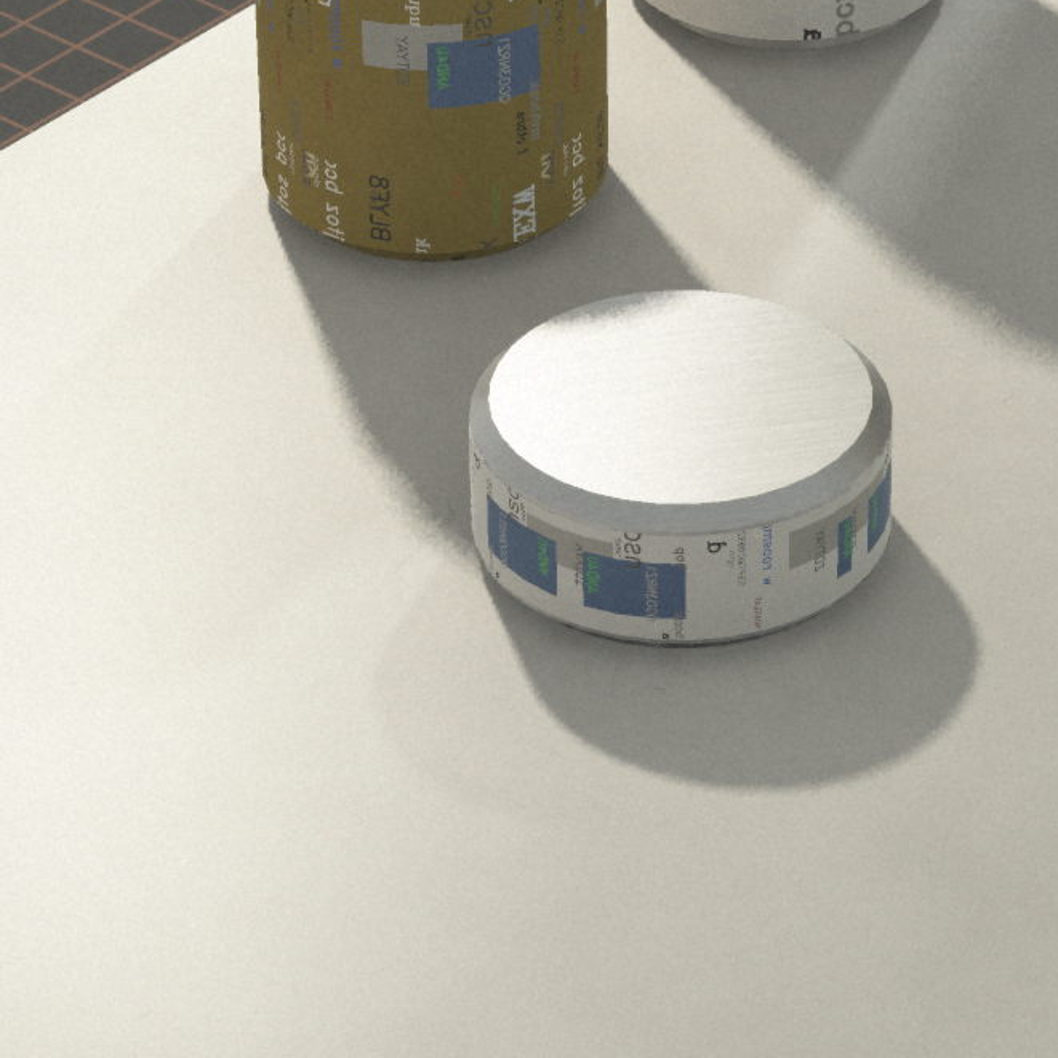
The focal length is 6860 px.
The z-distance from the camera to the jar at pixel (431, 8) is 5 feet.
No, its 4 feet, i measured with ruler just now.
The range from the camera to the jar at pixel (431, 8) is 4 feet.
